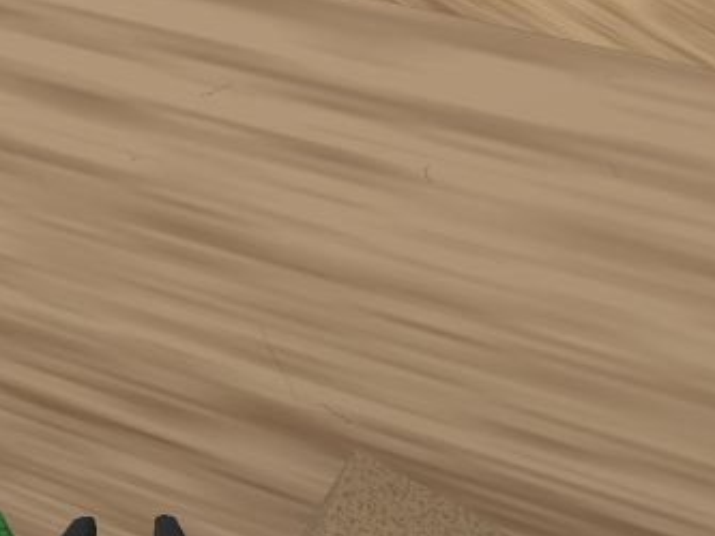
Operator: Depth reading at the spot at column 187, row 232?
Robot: 20 centimetres from the camera.
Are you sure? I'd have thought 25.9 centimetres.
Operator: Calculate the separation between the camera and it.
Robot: 20 centimetres.
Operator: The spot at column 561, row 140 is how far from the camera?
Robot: It's about 17.8 centimetres away.
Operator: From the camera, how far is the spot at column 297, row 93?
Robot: 18.5 centimetres, roughly.
